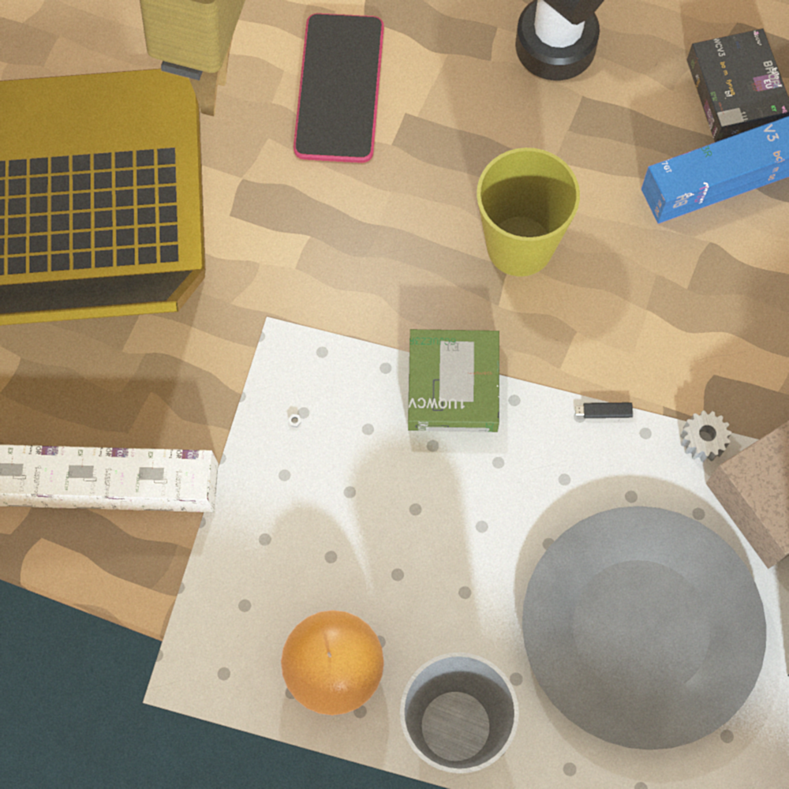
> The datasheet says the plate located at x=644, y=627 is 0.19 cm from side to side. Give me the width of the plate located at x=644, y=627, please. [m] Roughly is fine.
About 0.19 m, going by the photo. Is 0.19 cm a typo?
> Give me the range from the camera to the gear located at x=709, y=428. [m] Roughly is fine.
1.17 m
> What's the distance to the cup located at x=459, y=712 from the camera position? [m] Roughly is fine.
1.11 m
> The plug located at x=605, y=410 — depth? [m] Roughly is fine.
1.18 m
